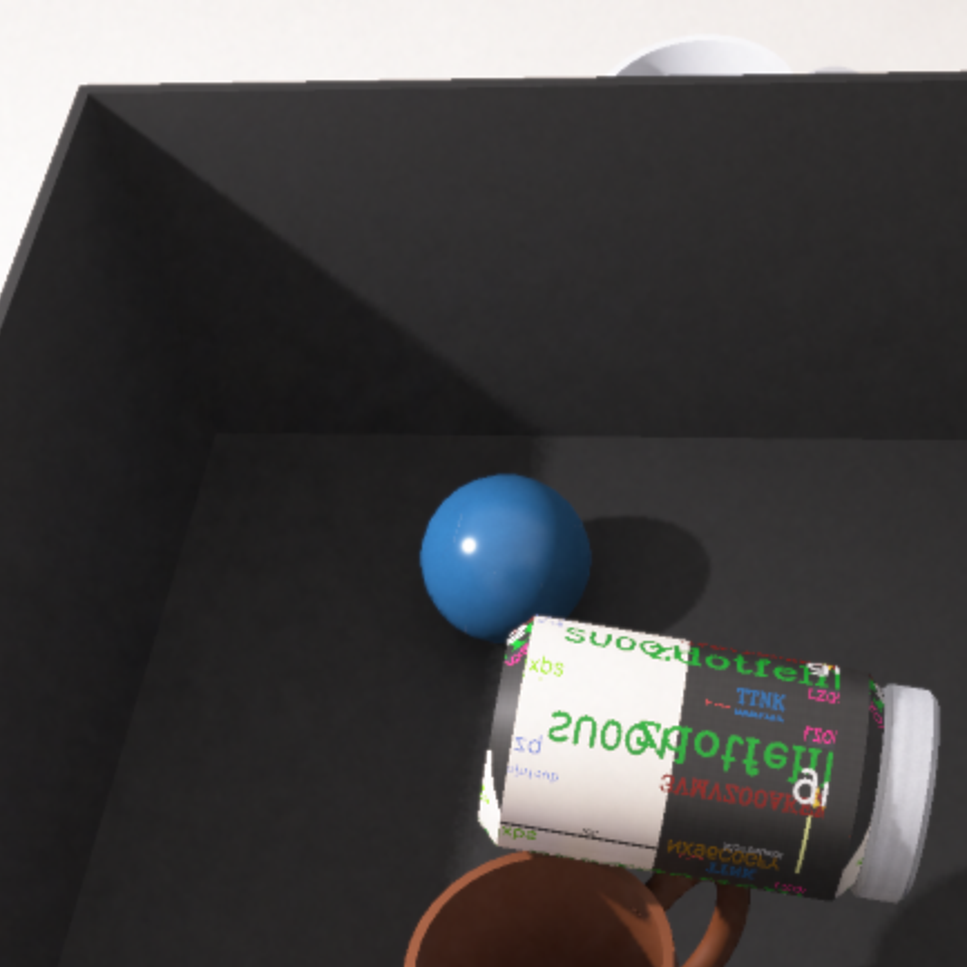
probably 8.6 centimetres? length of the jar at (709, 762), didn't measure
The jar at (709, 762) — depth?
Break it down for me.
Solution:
Real size ≈ 11.8 cm
Endpoints: (492, 726), (930, 799)
Size in pixels = sqrt((930 - 492)^2 + (799 - 726)^2) = 444 px
Focal length ≈ 2740 px
Depth = focal length * real size / size in pixels = 2740 * 11.8 / 444 = 72.8 cm
